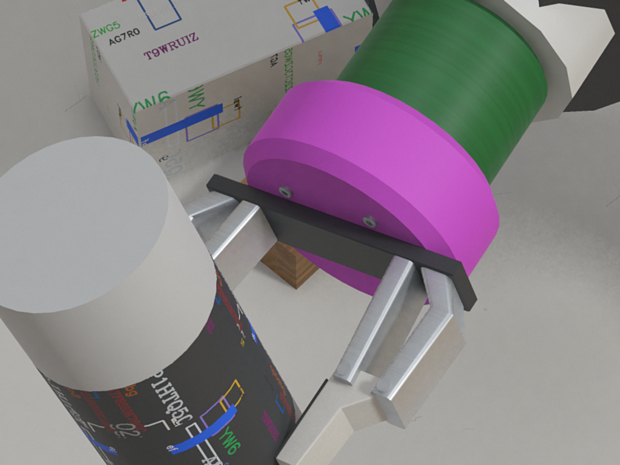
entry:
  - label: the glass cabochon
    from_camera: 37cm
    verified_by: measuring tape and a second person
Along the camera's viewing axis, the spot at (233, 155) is 110cm out.
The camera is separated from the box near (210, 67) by 105cm.
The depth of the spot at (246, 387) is 66cm.
